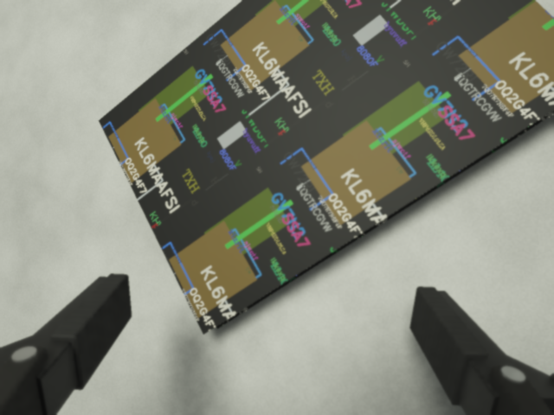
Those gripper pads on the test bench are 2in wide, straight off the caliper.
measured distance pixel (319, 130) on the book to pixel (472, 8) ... 2.8in.
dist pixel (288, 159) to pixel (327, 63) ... 1.7in.
